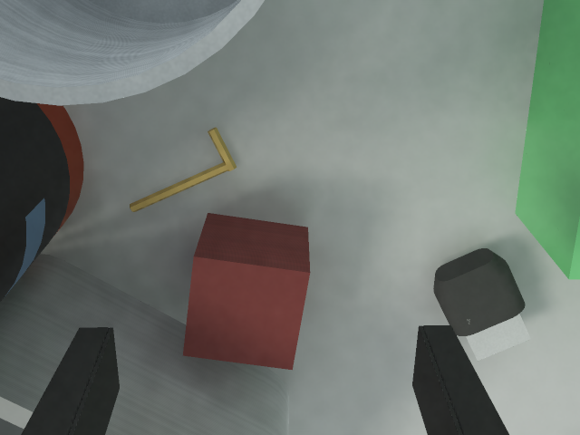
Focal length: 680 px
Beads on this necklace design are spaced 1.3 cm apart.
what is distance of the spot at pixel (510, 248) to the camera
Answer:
Around 23.1 cm.
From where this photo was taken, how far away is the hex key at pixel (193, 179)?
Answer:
Around 21.9 cm.
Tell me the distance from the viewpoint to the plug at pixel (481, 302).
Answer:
Around 22.2 cm.
